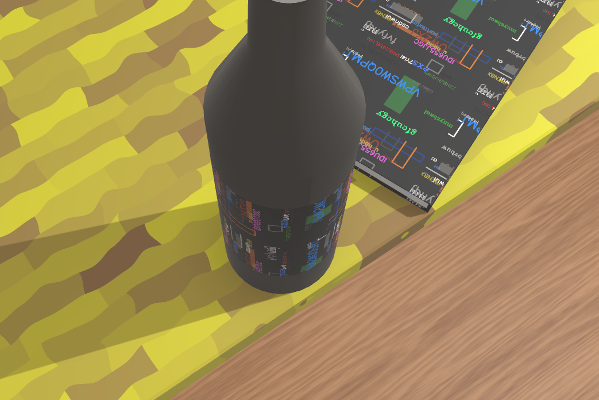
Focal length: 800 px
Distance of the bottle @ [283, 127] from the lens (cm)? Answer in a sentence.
The bottle @ [283, 127] sits about 33.7 centimetres away.
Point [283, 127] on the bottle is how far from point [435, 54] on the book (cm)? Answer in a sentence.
It comes to 28.3 centimetres.
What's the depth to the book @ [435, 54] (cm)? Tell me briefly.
About 58.8 centimetres from the camera.
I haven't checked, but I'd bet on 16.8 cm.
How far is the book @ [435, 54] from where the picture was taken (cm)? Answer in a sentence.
I'd estimate 58.8 centimetres.
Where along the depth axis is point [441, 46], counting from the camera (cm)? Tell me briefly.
59.1 centimetres.
